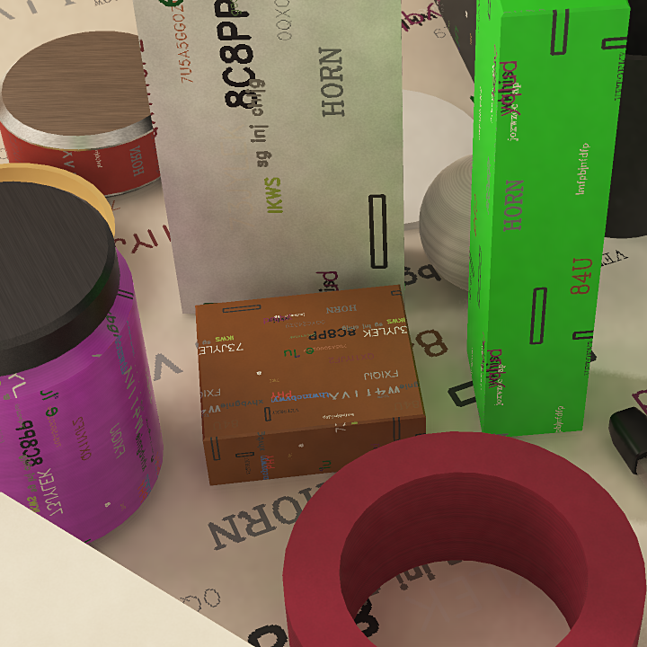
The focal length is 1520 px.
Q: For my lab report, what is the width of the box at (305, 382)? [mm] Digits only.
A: 78
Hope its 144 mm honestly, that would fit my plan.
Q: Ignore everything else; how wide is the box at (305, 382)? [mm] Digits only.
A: 78
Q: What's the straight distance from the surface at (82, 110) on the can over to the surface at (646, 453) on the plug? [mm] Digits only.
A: 284
